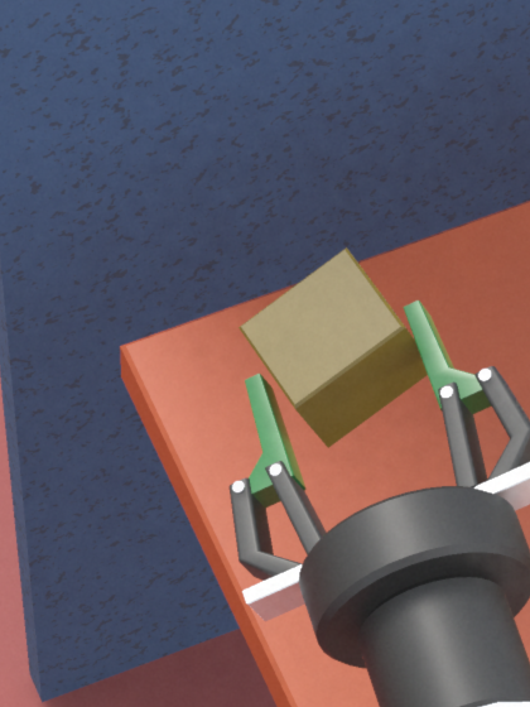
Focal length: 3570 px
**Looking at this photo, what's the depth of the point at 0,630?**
7 feet

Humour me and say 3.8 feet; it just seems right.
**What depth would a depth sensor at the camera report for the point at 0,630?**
7 feet

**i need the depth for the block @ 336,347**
4.2 feet

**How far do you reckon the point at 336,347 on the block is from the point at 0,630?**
2.9 feet

